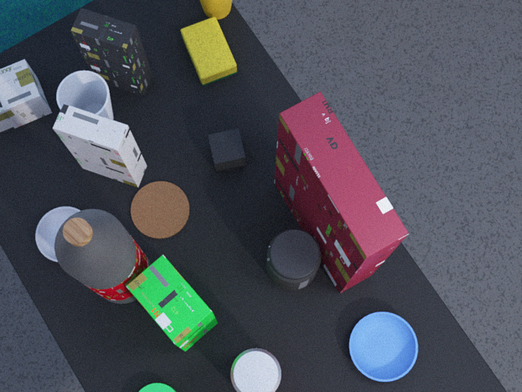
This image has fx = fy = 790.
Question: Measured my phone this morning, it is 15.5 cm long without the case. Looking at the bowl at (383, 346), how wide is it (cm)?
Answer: 9.7

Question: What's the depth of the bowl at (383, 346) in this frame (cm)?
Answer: 115.4

